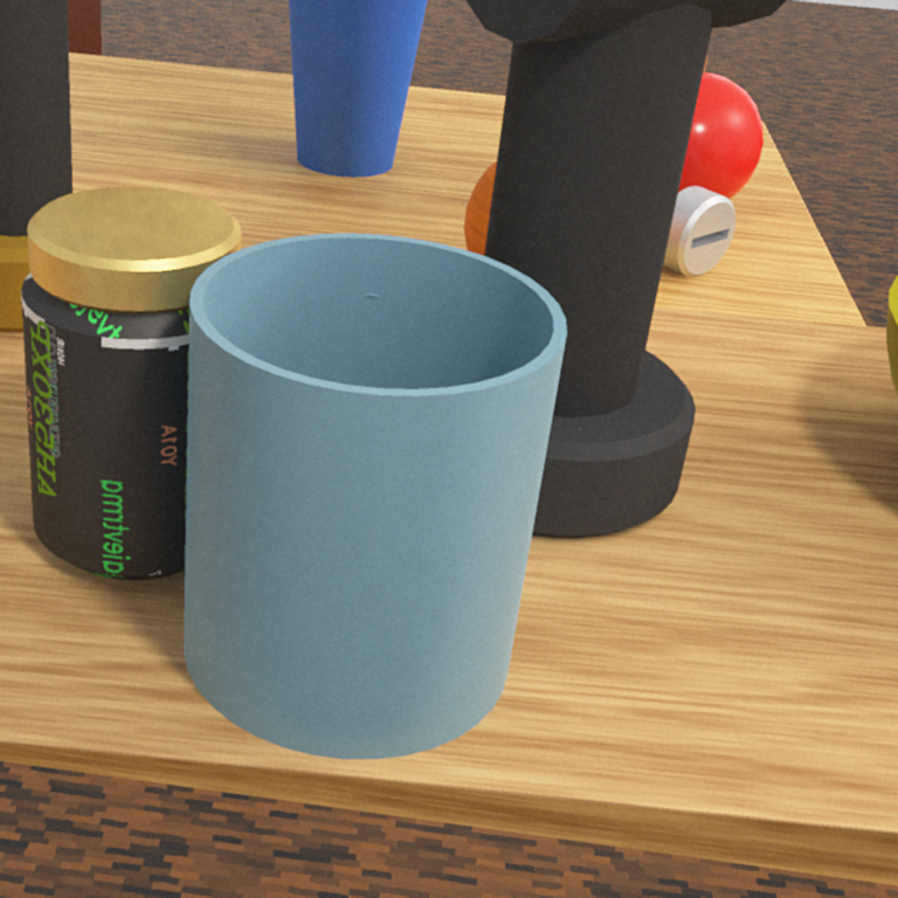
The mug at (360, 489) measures 0.085m across.
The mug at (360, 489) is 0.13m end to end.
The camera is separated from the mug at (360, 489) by 0.291m.
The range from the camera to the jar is 0.345m.
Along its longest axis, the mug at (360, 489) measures 0.13m.
